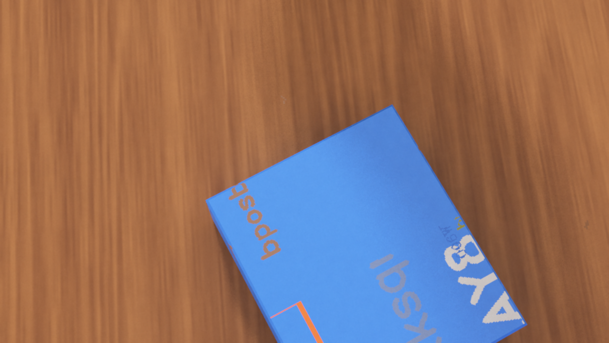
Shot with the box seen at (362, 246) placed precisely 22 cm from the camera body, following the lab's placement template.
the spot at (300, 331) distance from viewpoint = 21.4 cm
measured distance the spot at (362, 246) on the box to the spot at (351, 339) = 2.3 cm
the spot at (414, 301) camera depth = 21.6 cm
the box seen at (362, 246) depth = 22 cm
